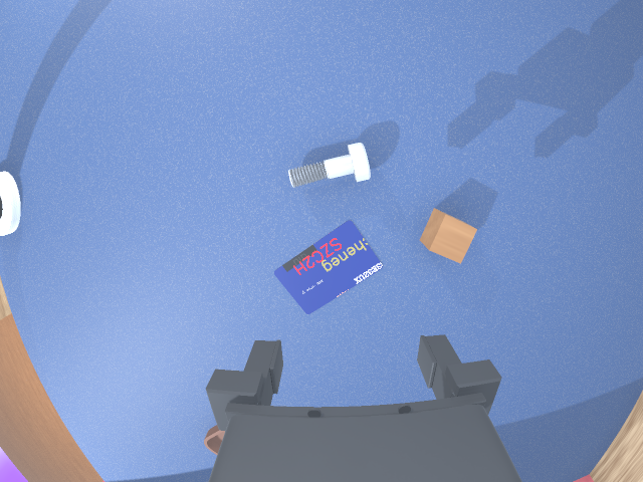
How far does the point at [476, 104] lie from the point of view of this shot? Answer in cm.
Depth: 23.7 centimetres.
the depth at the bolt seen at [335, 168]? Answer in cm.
About 23.7 centimetres.
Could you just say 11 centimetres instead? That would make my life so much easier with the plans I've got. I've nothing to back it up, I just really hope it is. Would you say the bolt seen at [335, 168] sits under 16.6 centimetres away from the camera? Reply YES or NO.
NO
